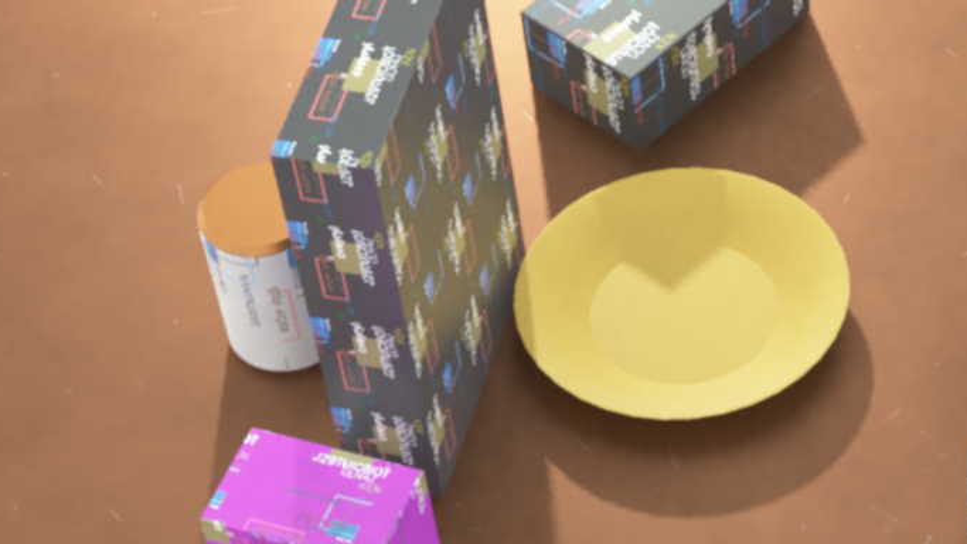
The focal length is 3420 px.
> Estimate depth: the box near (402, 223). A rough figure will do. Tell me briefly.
Roughly 1.8 metres.
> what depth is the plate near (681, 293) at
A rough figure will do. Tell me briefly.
Looks like 2.1 metres.
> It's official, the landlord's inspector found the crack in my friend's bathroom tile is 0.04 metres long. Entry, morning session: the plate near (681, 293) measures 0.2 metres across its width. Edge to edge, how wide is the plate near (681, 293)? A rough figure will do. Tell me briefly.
The answer is 0.2 metres.
